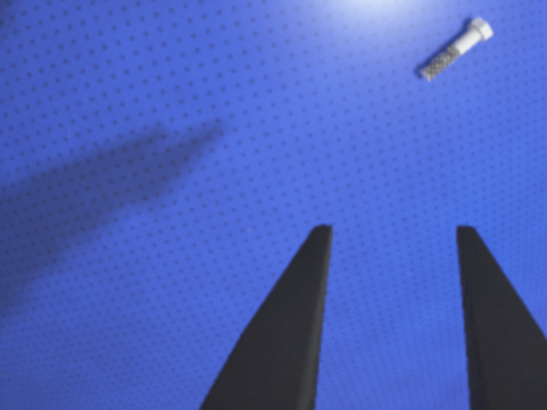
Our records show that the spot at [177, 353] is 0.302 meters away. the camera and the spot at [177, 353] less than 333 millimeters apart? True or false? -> true
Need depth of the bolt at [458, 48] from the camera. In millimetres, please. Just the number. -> 209
